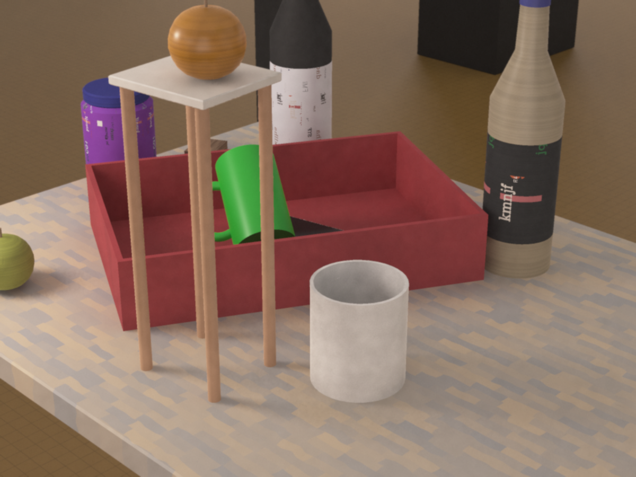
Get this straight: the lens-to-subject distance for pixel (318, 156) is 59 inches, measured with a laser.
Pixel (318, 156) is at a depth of 59 inches.
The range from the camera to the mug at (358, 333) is 42 inches.
